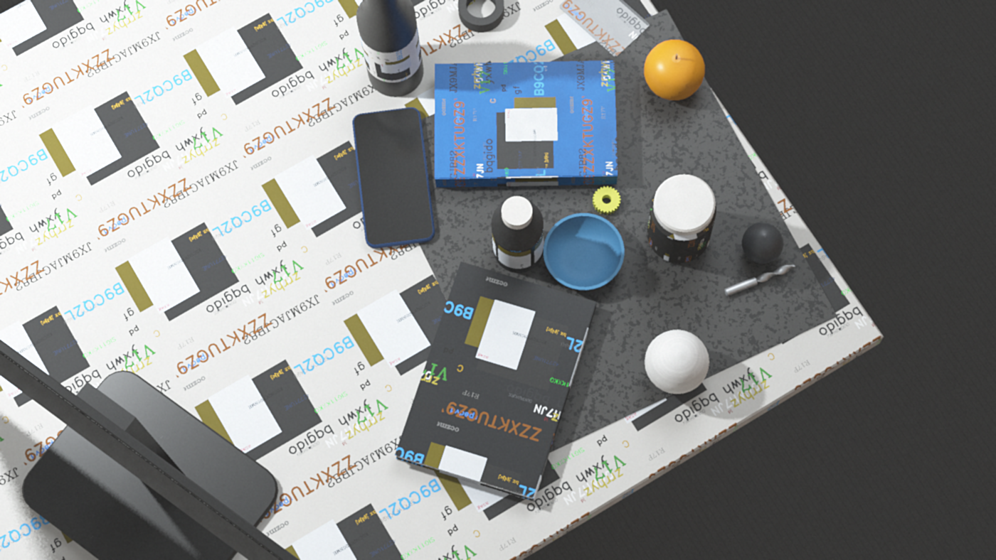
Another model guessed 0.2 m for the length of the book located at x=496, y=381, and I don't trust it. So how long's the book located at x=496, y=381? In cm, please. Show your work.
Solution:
Depth ≈ 197.3 cm
Endpoints: (464, 479), (527, 281)
Apparent span = sqrt((527 - 464)^2 + (479 - 281)^2) = 208 px
Focal length ≈ 1950 px
Physical span = depth * apparent span / focal length = 197.3 * 208 / 1950 = 21.0 cm
